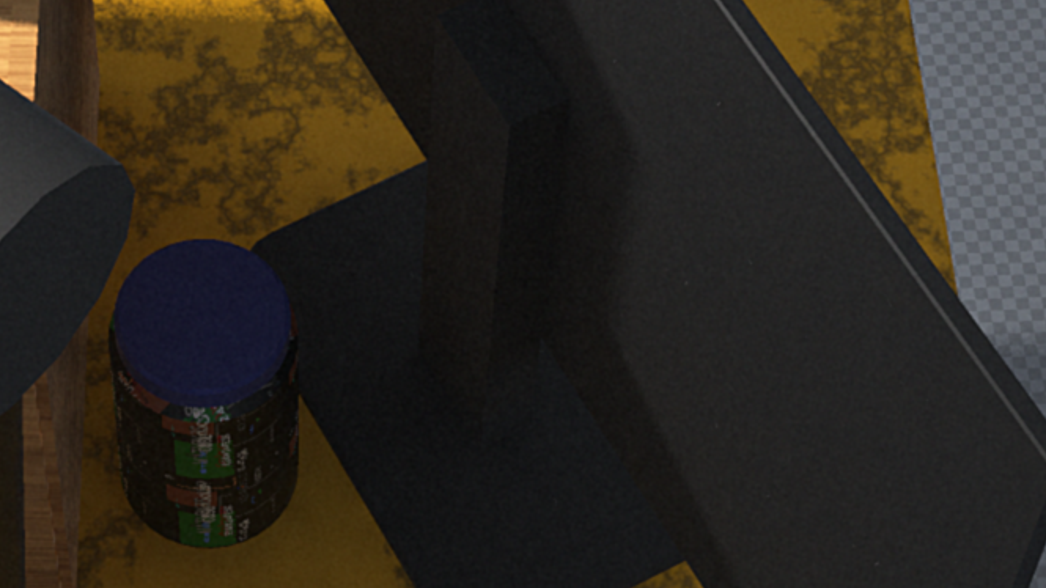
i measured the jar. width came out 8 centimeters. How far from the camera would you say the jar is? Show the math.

Actual size = 8.0 cm (from the question)
Opposite edges: (114, 393), (298, 393)
Apparent size = 298 - 114 = 184 px
Focal length ≈ 3750 px
Distance from the camera = focal length * actual size / apparent size = 3750 * 8.0 / 184 = 163.0 cm
